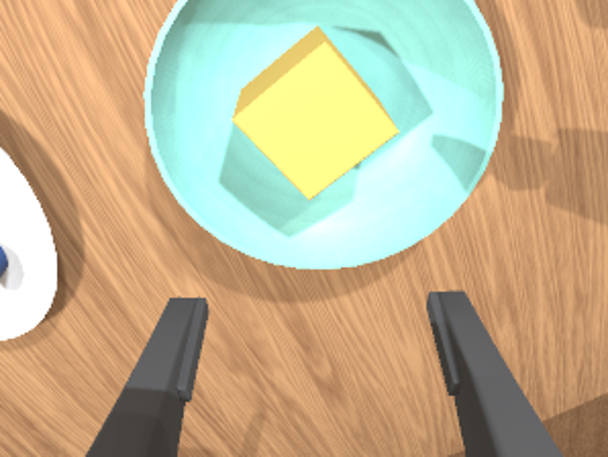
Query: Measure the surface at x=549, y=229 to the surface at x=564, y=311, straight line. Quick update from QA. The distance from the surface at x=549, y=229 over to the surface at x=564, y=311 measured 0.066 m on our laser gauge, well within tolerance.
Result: 0.066 m
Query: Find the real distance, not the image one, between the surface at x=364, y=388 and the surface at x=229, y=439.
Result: 0.102 m
